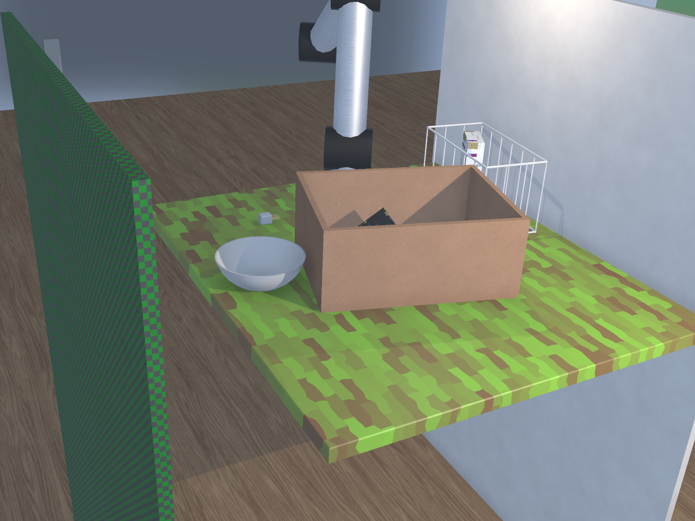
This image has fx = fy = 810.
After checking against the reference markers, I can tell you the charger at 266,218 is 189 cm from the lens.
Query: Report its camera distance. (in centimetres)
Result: 189 cm
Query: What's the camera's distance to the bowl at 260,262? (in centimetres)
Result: 170 cm
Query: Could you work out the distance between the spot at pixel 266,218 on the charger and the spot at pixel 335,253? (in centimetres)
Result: 43 cm
